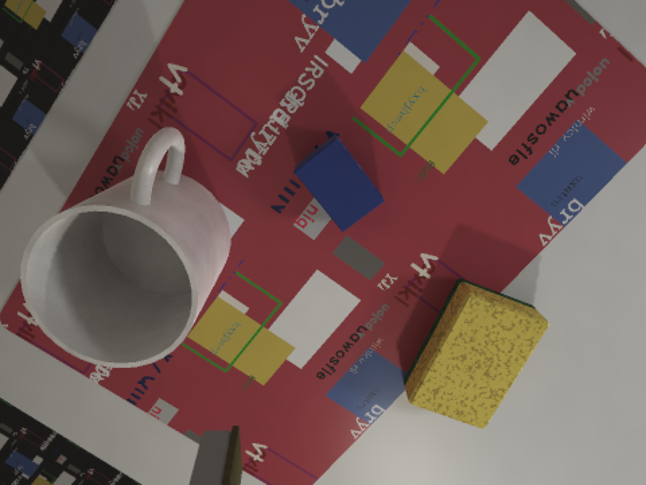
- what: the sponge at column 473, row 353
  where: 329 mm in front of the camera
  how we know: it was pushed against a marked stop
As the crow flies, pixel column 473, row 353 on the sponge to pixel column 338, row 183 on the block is 150 mm.
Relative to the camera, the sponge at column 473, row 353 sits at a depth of 329 mm.
